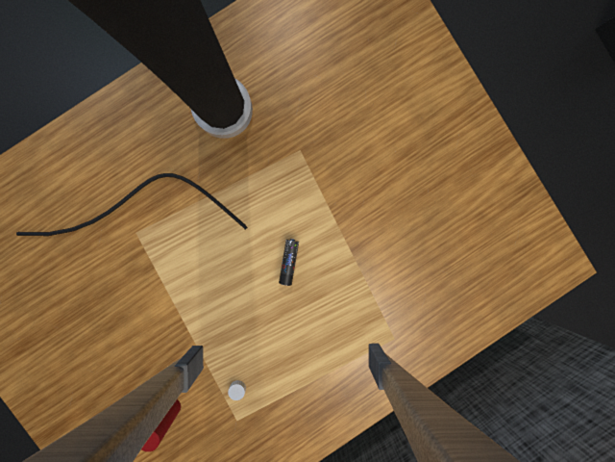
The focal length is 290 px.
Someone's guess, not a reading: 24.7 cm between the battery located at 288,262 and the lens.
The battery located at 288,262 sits 44.5 cm from the camera.
